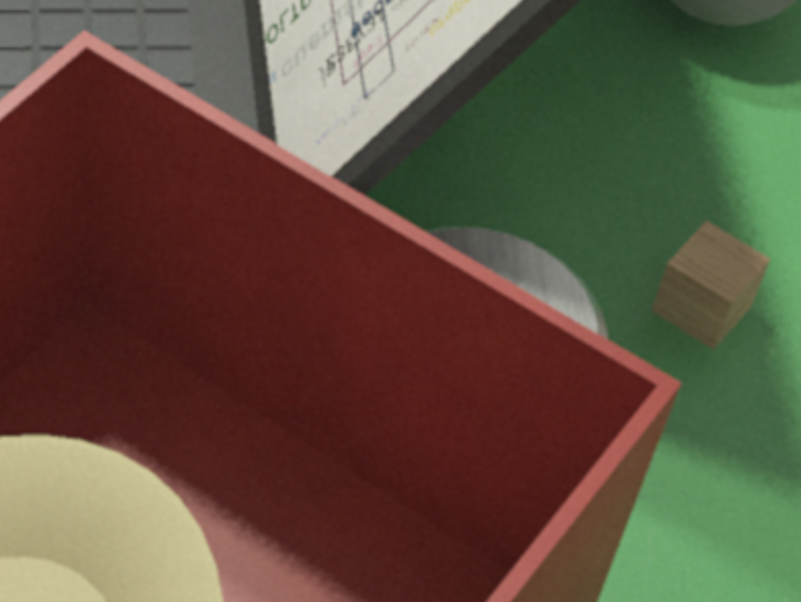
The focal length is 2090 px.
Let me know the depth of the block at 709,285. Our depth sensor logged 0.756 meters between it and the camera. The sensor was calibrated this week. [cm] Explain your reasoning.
Depth = 75.6 cm (as stated)
No estimate is needed, so the answer is 75.6 cm.
